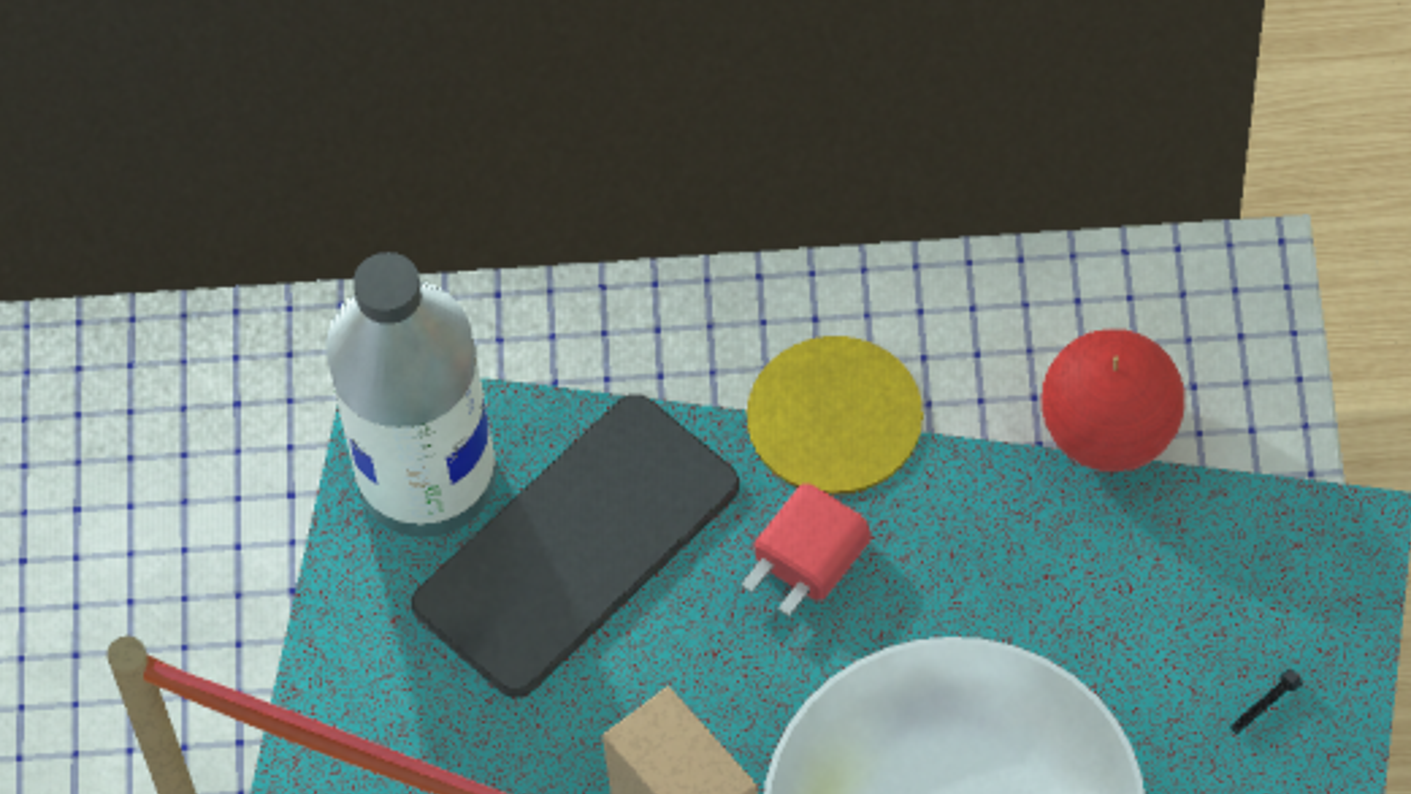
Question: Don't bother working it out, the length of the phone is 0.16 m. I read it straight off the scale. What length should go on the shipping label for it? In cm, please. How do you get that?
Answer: True size: about 16.0 cm (your figure)
So the length is 16.0 cm.
